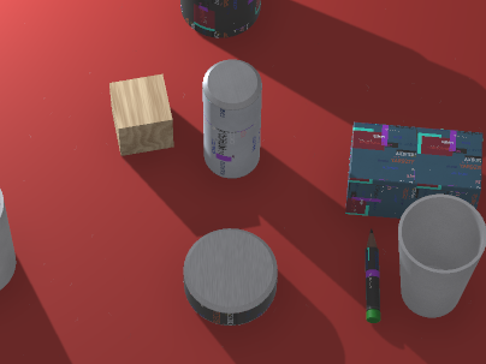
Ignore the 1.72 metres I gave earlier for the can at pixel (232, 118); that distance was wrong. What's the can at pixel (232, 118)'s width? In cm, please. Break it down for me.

Distance from the camera: about 174.2 cm
Edges: (203, 118), (260, 118)
Apparent size = 260 - 203 = 57 px
Focal length: about 1930 px
Physical size = distance from the camera * apparent size / focal length = 174.2 * 57 / 1930 = 5.1 cm
